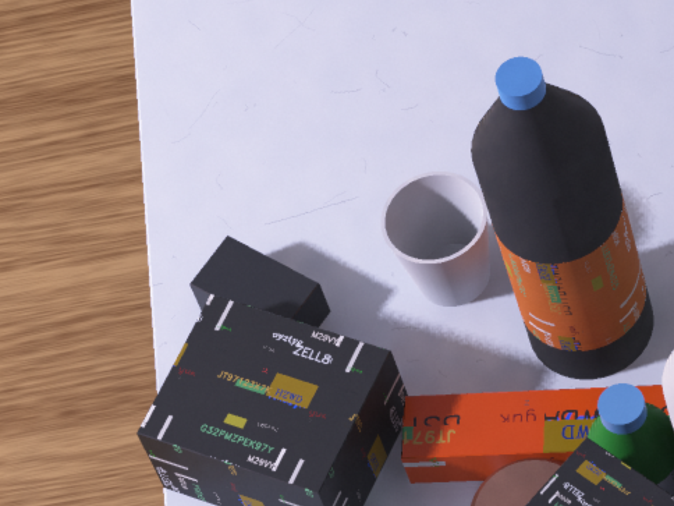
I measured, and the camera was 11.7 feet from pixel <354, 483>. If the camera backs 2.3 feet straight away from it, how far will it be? 14 feet.
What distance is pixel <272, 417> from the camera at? About 11.6 feet.
